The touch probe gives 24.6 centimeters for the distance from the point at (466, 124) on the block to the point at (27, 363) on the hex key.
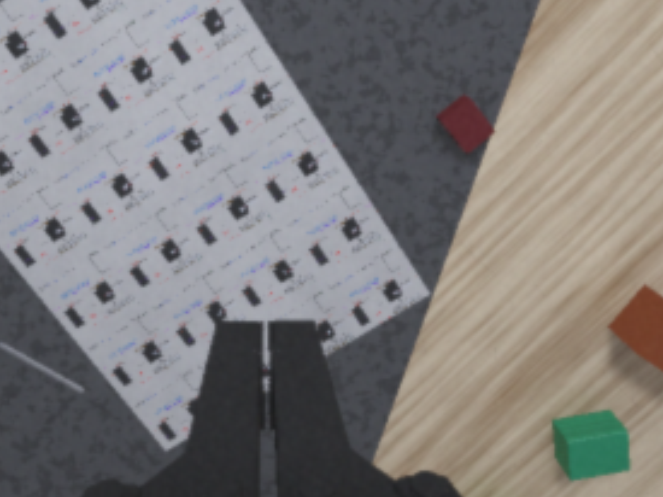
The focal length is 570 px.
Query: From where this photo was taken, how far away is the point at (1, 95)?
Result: 23.6 centimeters.
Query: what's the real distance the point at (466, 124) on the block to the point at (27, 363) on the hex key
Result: 24.6 centimeters.
